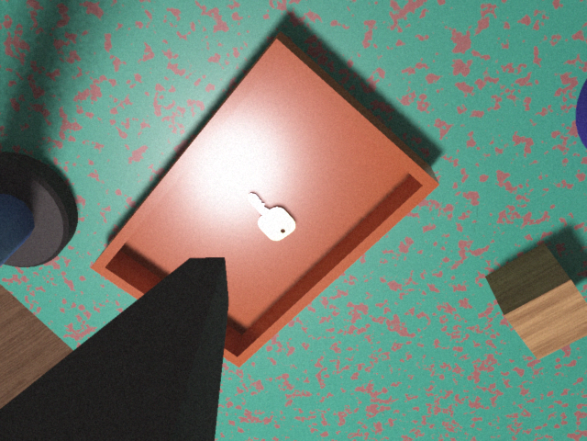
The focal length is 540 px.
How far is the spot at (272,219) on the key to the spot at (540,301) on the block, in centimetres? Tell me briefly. About 19.9 cm, straight-line.
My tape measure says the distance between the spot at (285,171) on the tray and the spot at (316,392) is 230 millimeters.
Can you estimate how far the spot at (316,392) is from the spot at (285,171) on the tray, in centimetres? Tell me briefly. 23 cm
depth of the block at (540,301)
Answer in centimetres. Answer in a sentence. The camera is 39.6 cm from the block at (540,301).
